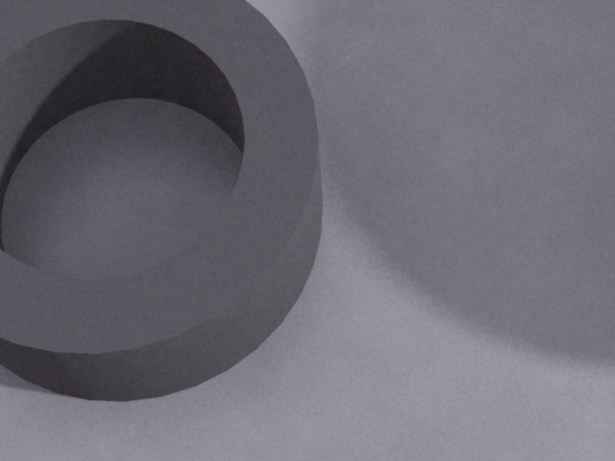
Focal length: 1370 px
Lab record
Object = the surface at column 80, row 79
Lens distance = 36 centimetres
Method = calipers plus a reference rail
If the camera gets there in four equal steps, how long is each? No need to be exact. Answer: 9 centimetres
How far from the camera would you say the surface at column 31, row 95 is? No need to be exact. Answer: Roughly 35 centimetres
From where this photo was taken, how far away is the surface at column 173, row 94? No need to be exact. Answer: Roughly 37 centimetres
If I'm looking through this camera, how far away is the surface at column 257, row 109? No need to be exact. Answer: Roughly 32 centimetres
